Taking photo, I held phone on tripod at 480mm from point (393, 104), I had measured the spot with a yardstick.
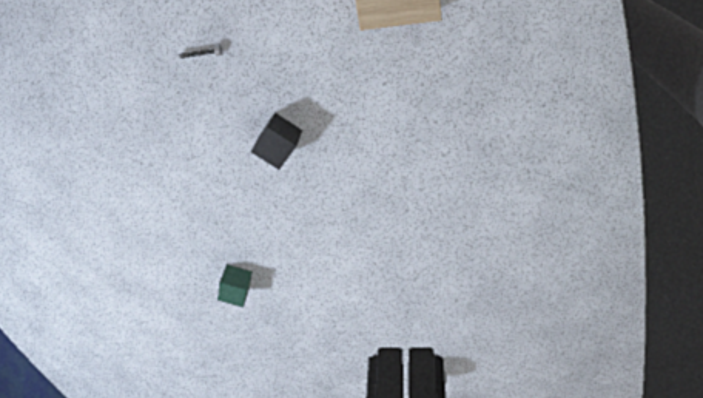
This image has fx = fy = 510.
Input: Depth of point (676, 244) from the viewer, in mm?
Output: 1569mm
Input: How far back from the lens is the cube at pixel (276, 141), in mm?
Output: 476mm
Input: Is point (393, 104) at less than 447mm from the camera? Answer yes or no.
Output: no
